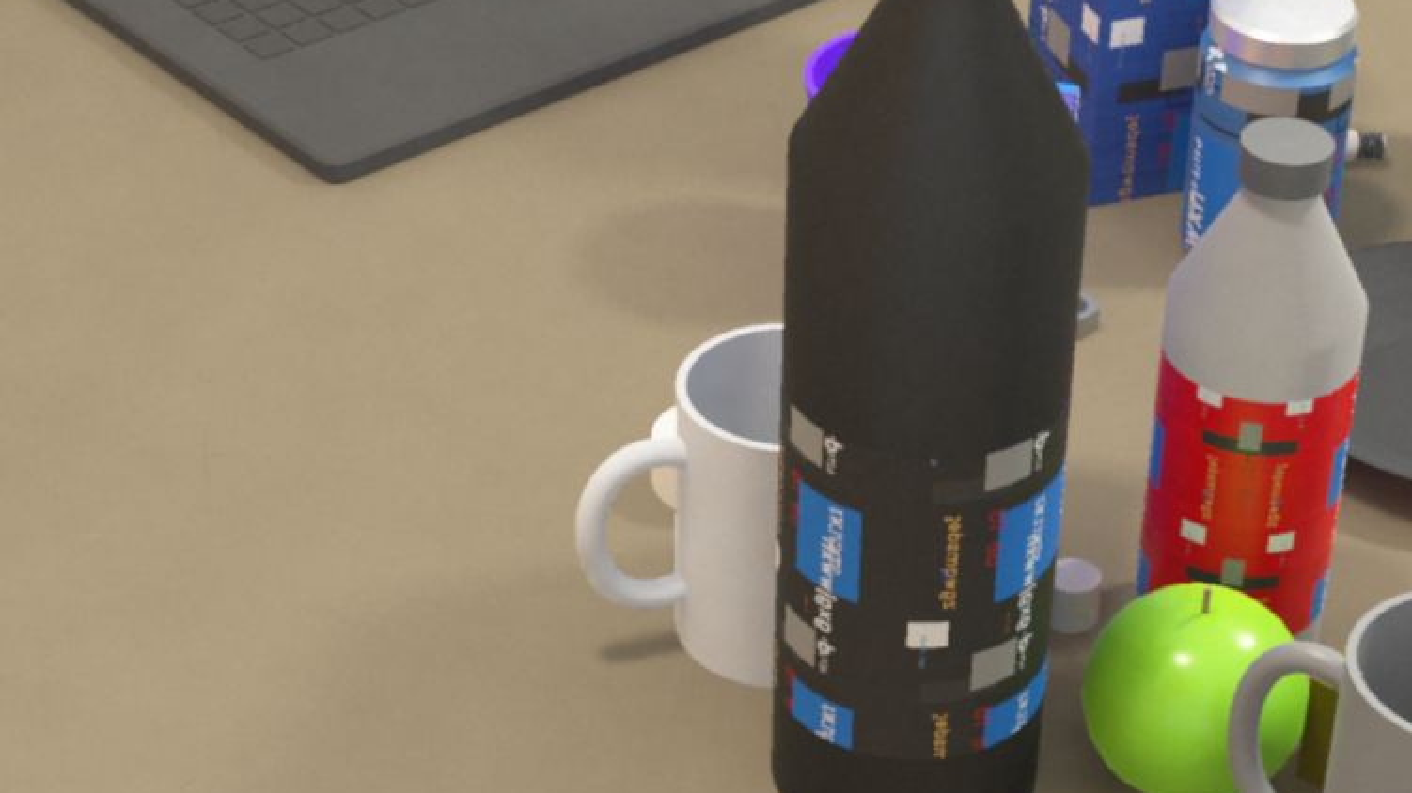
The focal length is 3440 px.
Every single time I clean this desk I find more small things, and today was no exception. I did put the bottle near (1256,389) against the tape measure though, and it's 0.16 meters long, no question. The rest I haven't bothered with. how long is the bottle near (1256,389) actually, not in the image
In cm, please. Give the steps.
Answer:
Physical size = 16.0 cm (your figure)
So the length is 16.0 cm.
